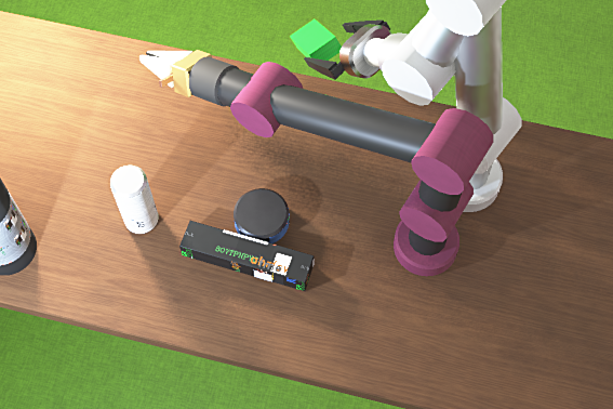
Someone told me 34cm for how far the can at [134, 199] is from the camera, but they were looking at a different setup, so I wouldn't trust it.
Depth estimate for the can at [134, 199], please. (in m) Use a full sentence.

The range from the camera to the can at [134, 199] is 1.43 meters.

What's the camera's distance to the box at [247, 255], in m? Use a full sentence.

The camera sees the box at [247, 255] at a depth of 1.47 meters.

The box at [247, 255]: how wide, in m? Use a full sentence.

For the box at [247, 255], the width is 0.05 meters.

